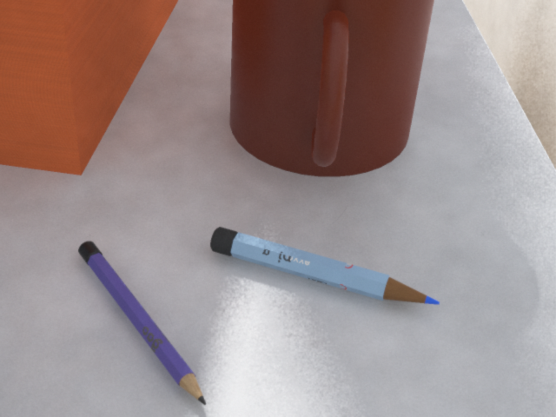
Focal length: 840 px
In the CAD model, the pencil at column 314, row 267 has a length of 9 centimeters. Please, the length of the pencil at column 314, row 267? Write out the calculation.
Actual size: about 9.0 cm (given)
So the length is 9.0 cm.
